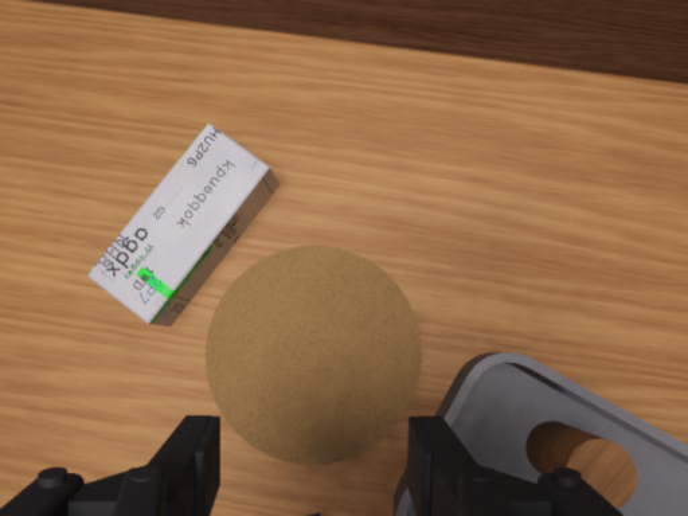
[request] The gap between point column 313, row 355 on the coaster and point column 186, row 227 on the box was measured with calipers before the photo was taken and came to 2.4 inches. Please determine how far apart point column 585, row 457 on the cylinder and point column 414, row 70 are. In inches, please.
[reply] It comes to 5.7 inches.
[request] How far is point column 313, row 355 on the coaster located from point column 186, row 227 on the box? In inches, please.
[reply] Straight line: 2.4 inches.
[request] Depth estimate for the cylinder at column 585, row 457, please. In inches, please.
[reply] 6.5 inches from the camera.
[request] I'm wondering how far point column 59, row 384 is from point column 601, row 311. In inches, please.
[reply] Straight line: 7.5 inches.
